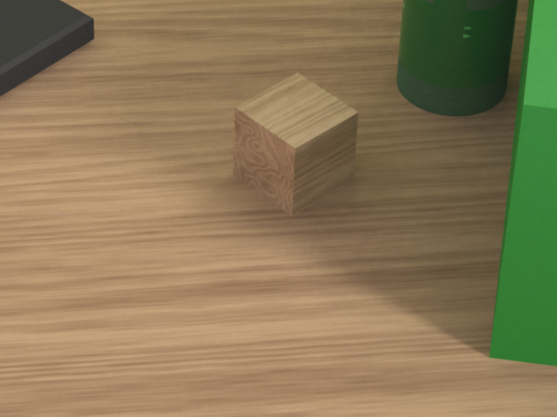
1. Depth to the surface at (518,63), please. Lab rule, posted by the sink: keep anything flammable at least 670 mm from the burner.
about 940 mm
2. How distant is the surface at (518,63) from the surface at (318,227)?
about 146 mm
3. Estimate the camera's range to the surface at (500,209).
about 863 mm
